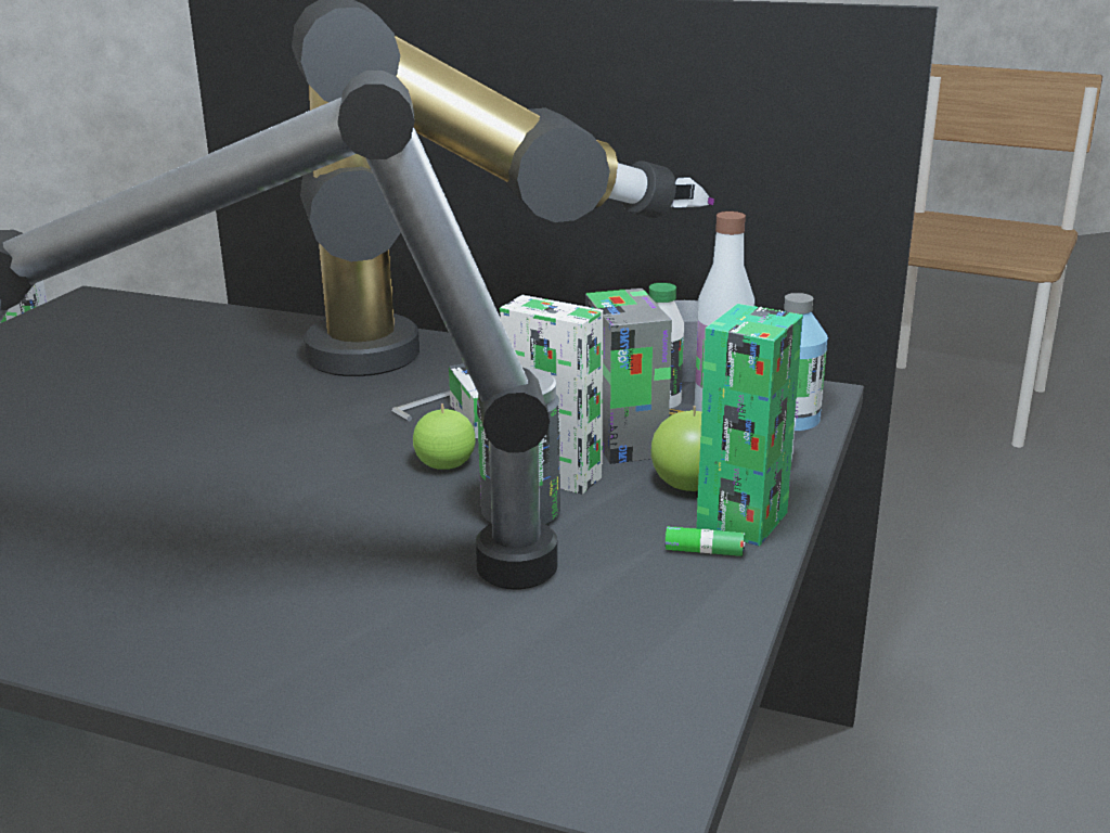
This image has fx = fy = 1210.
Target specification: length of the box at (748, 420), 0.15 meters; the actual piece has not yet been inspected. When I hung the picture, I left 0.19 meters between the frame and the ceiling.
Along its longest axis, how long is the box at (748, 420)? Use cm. ~20.7 centimetres
